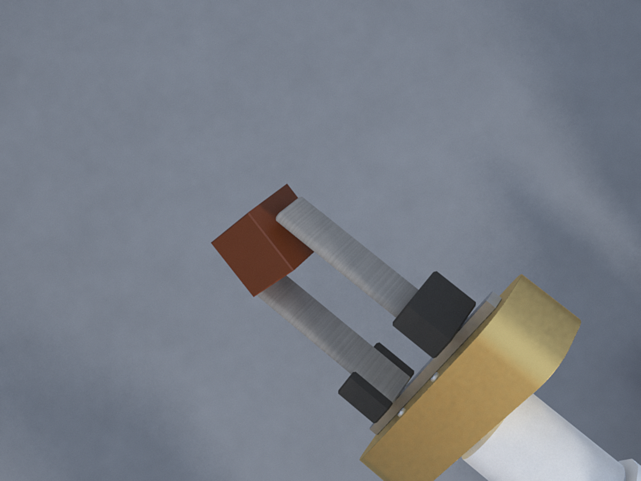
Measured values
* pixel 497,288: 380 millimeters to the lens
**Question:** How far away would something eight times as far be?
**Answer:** 3040 millimeters.

